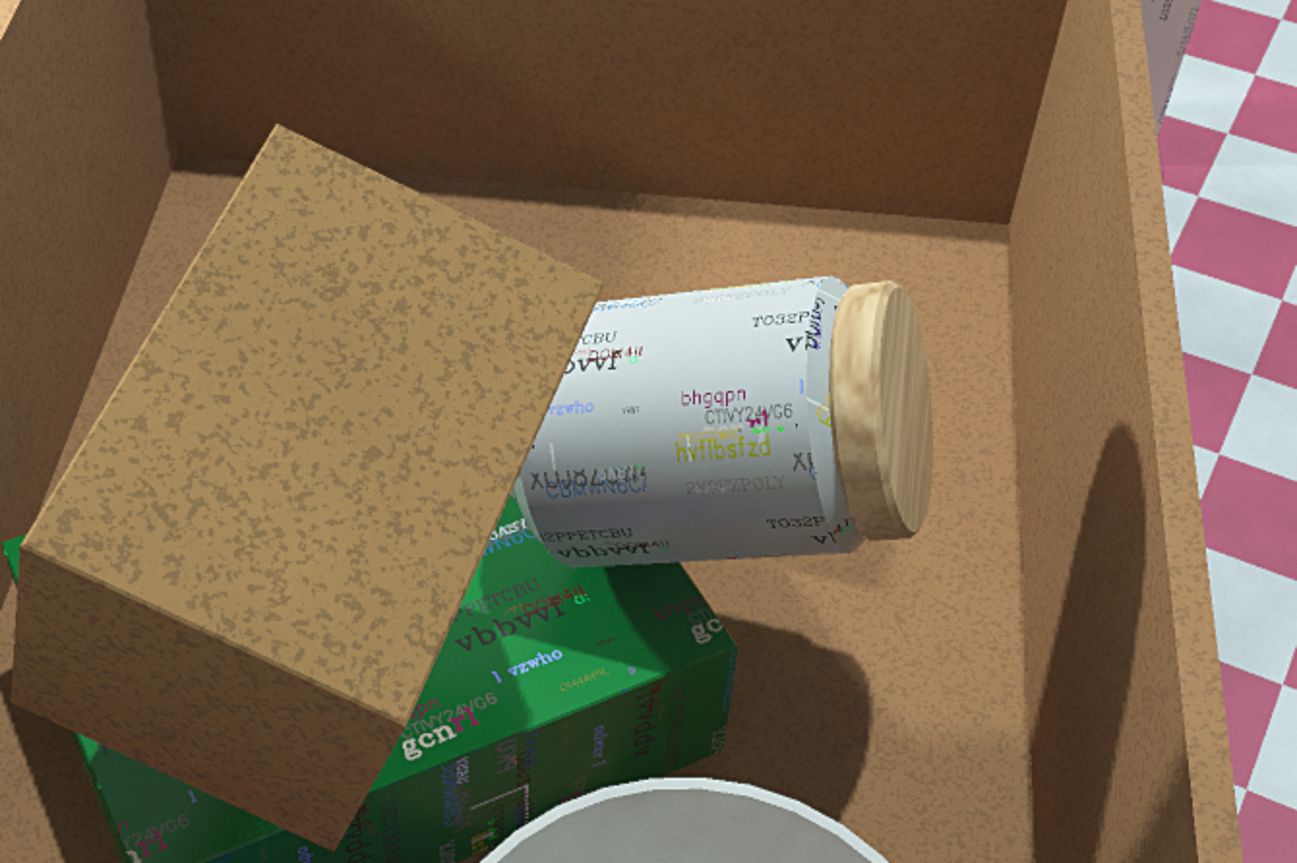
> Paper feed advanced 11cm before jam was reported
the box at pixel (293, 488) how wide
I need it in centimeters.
Width-wise, the box at pixel (293, 488) comes in at 9.6 cm.
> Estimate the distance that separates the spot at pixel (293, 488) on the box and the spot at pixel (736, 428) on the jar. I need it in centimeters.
As the crow flies, the spot at pixel (293, 488) on the box to the spot at pixel (736, 428) on the jar is 15.7 cm.
